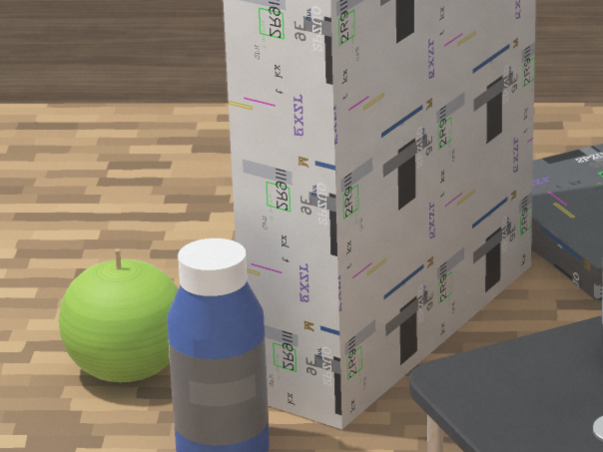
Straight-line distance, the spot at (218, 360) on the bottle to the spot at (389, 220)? approx. 111 mm
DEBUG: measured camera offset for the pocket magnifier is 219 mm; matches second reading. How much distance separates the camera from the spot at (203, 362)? approx. 1008 mm
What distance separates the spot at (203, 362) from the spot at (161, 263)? approx. 215 mm
